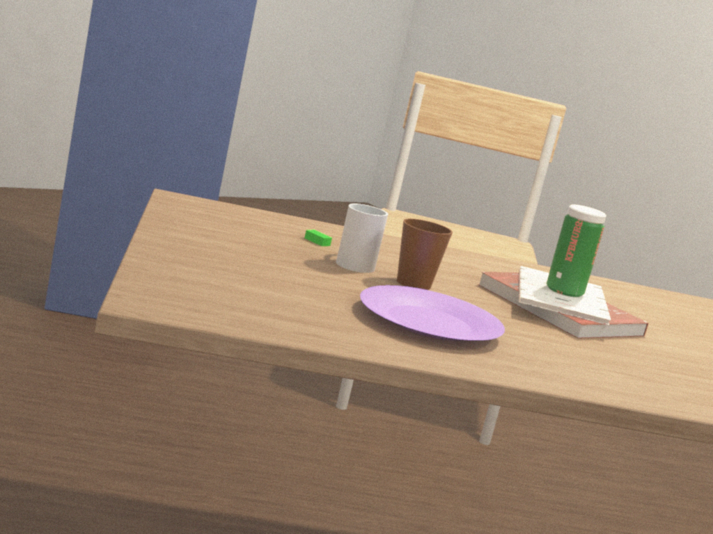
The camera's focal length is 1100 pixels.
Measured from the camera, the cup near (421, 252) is 181 cm away.
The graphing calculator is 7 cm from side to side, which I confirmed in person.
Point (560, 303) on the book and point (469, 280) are 20 cm apart.
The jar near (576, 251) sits 185 cm from the camera.
